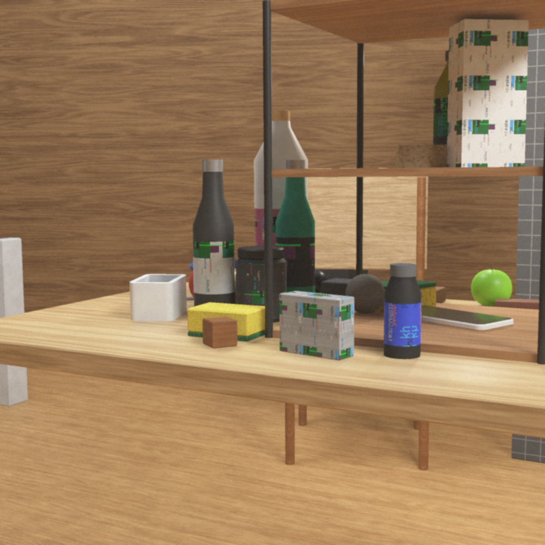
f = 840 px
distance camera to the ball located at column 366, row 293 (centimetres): 117
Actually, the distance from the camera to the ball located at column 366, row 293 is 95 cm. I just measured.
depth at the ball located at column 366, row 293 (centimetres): 95
